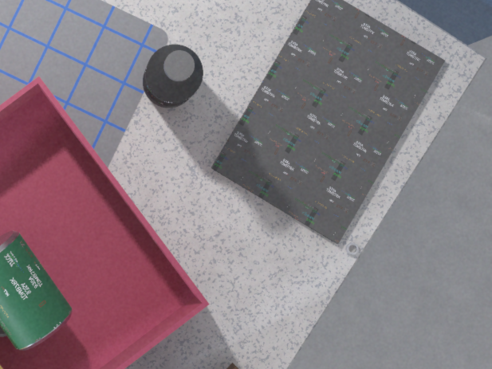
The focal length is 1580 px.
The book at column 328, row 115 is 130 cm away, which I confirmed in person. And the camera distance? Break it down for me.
Depth = 130.0 cm (from the question)
No estimate is needed, so the answer is 130.0 cm.
